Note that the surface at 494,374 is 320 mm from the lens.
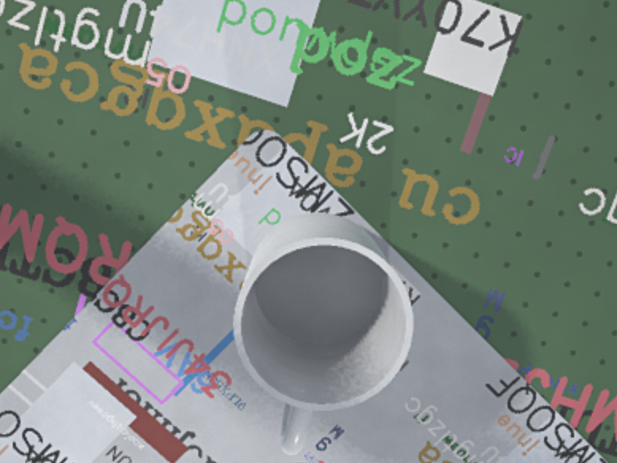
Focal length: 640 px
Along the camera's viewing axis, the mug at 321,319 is 311 mm out.
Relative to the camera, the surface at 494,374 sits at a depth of 320 mm.
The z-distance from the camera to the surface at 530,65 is 297 mm.
